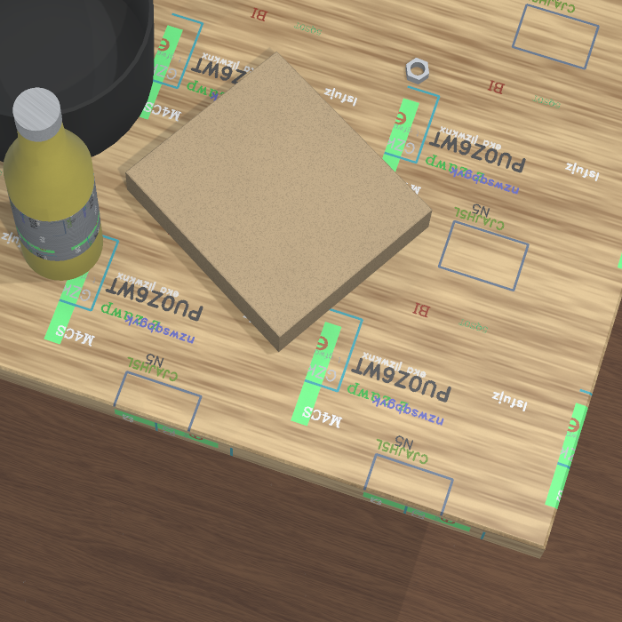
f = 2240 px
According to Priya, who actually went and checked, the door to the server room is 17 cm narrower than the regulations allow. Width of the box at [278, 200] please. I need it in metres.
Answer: 0.17 meters or so.
